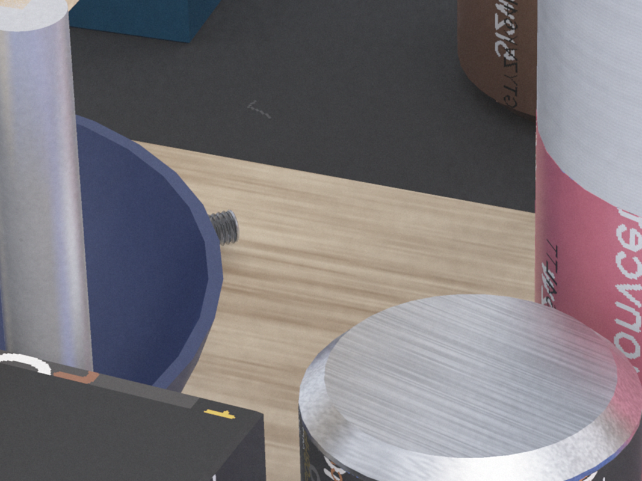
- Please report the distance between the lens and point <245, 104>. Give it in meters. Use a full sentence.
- Point <245, 104> sits 0.89 m from the camera.
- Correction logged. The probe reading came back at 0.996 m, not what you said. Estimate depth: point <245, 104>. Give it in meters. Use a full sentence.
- Point <245, 104> sits 0.996 m from the camera.
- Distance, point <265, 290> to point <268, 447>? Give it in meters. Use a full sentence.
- Going straight from point <265, 290> to point <268, 447> covers 0.068 m.
